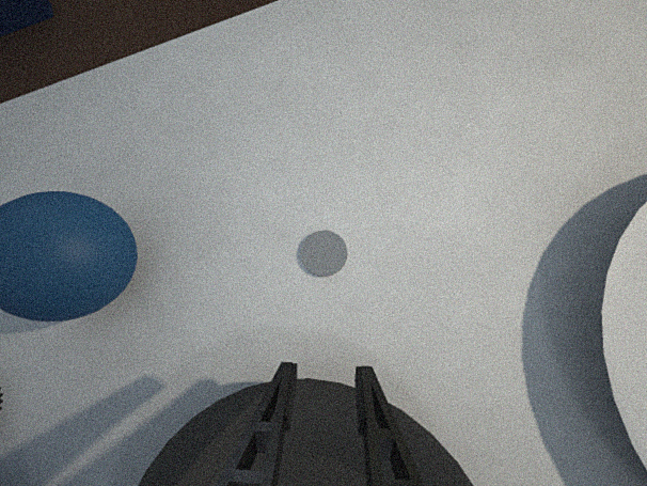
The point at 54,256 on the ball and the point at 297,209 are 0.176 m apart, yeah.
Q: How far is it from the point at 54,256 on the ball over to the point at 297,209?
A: 0.176 m
